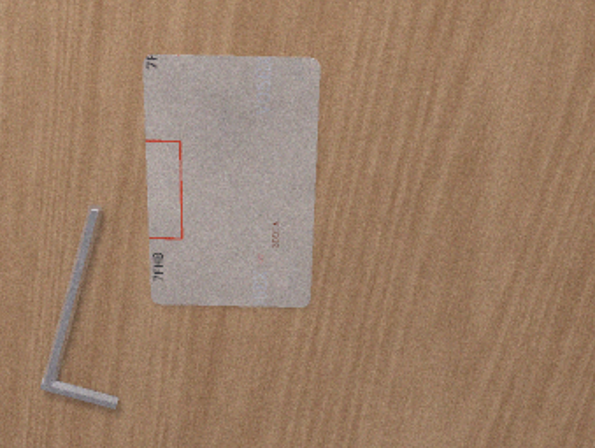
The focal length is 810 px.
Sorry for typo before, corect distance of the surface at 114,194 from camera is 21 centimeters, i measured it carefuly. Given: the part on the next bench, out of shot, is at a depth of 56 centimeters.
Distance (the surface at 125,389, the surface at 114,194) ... 6 centimeters
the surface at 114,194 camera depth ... 21 centimeters
